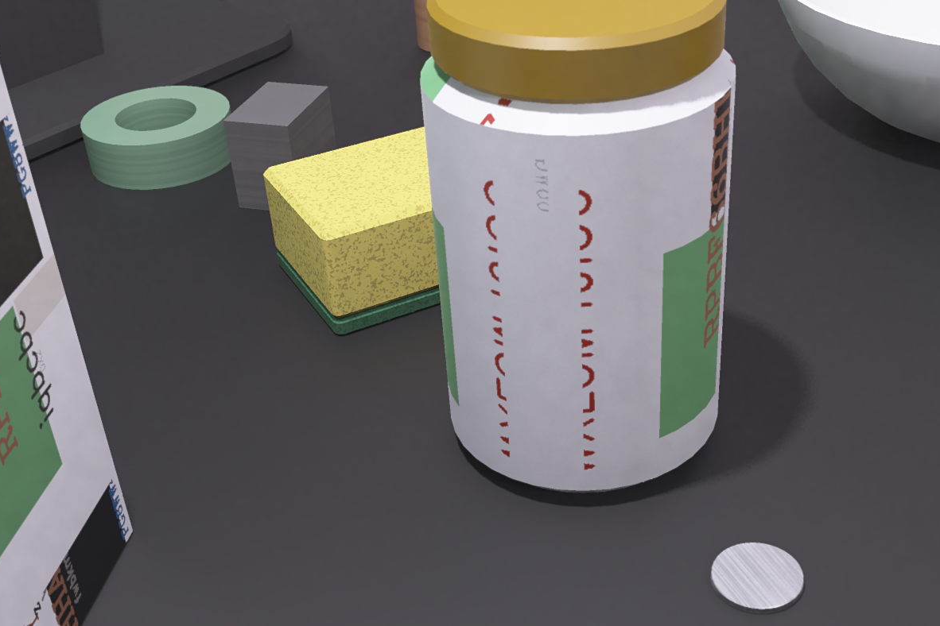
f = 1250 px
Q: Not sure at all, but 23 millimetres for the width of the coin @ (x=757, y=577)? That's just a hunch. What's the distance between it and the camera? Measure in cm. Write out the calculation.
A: True size ≈ 2.2 cm
Opposite edges: (711, 578), (803, 578)
Apparent size = 803 - 711 = 92 px
Depth = focal length * true size / apparent size = 1250 * 2.2 / 92 = 29.9 cm
